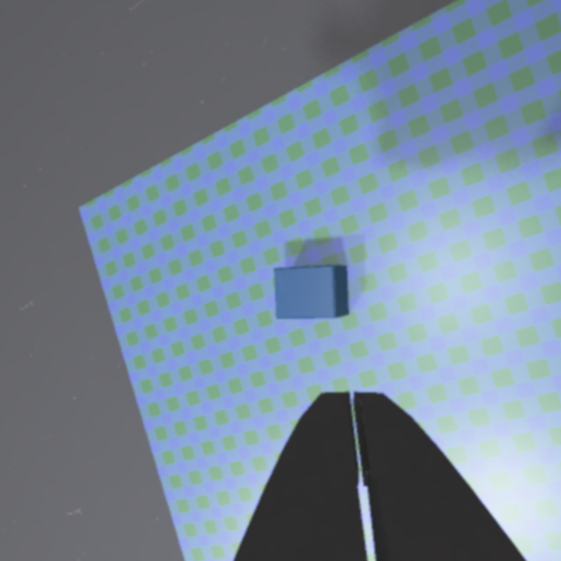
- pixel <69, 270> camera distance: 35 cm
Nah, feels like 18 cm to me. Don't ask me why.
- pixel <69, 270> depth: 35 cm
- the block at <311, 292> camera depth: 25 cm
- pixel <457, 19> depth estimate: 24 cm
